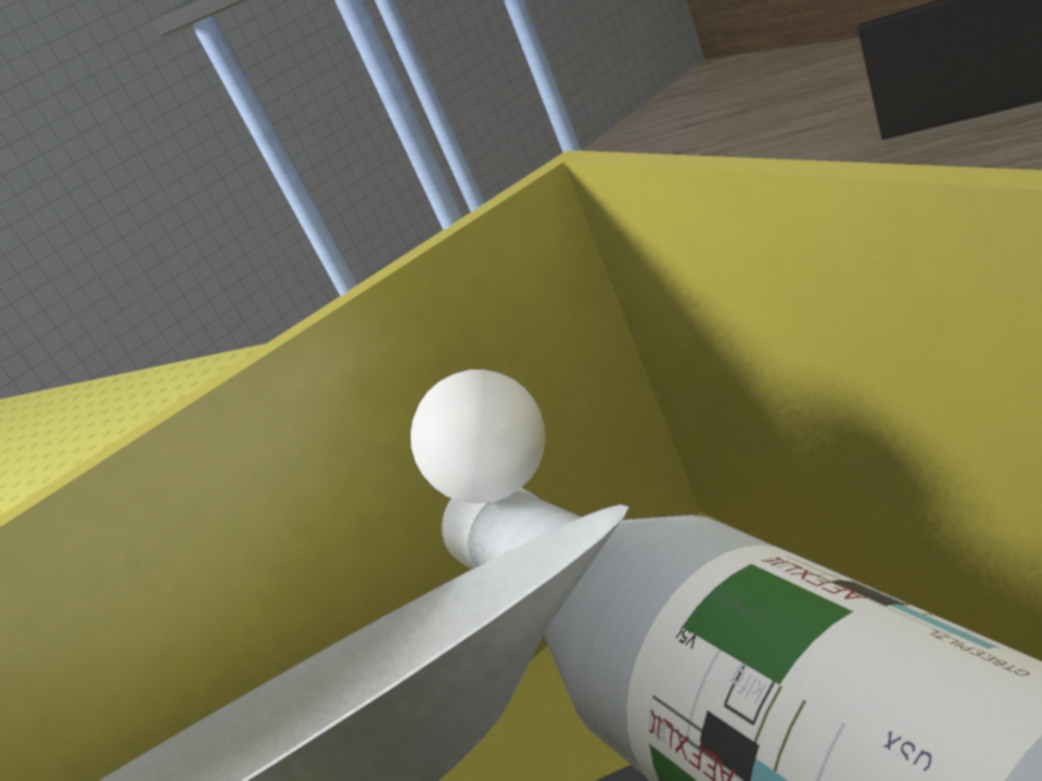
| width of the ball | 38 millimetres. |
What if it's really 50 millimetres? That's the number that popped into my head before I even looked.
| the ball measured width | 38 millimetres. |
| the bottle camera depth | 180 millimetres. |
